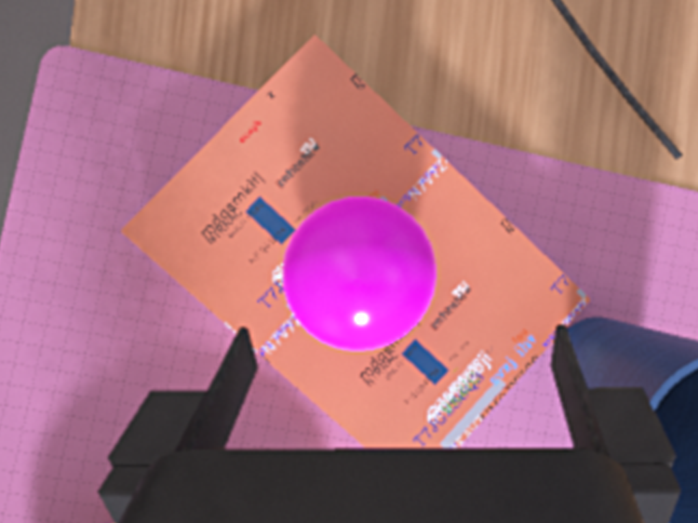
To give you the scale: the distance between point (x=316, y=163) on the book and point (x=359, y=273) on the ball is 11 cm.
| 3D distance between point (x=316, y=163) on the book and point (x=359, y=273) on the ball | 11 cm |
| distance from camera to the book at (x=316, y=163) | 31.9 cm |
